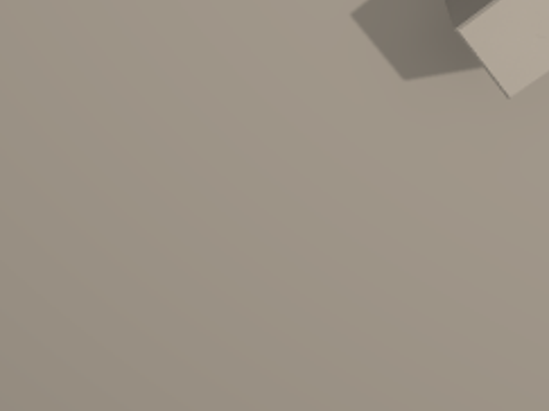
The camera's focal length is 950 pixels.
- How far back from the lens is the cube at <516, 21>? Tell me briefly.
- 27.1 cm, roughly.
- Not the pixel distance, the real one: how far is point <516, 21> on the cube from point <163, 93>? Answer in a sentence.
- I get 11.4 cm.
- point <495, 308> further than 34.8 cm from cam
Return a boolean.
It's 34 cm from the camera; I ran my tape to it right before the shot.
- false
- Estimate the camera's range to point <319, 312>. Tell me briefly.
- 34.4 cm from the camera.
